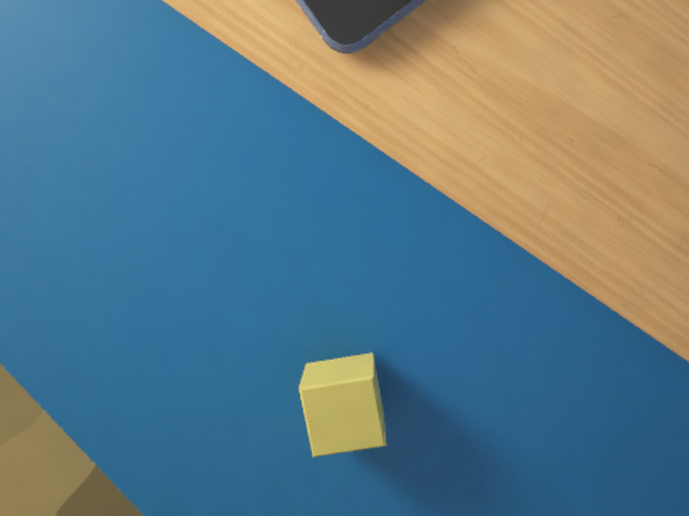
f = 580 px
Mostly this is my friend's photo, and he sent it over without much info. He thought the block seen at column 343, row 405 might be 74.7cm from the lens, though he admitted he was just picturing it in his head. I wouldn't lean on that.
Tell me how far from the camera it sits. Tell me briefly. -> I'd estimate 21.4cm.
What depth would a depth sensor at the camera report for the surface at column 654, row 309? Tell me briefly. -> It's roughly 23.1cm from the lens.
